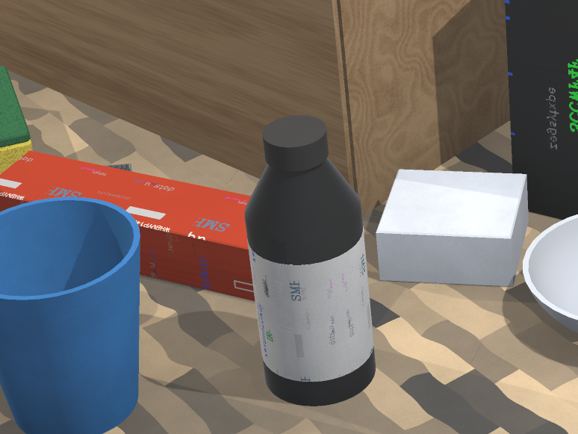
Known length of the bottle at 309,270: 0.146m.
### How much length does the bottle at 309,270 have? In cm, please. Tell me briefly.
14.6 centimeters, as you mentioned.

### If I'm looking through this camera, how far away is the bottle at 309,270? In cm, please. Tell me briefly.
That's 89.4 centimeters.

